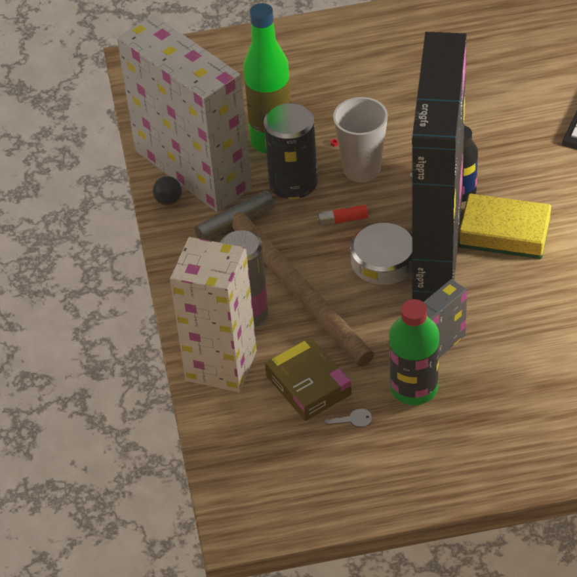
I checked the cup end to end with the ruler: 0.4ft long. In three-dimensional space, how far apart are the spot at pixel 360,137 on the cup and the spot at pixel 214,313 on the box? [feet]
1.4ft
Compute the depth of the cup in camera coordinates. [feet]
It's 8.3ft away.
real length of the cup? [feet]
0.4ft, as you mentioned.
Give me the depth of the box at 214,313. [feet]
7.5ft from the camera.
